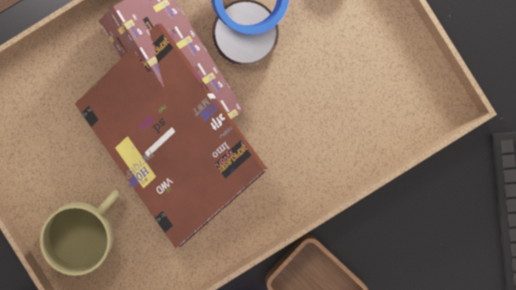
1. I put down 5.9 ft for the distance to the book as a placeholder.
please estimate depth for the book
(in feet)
Roughly 6.3 ft.
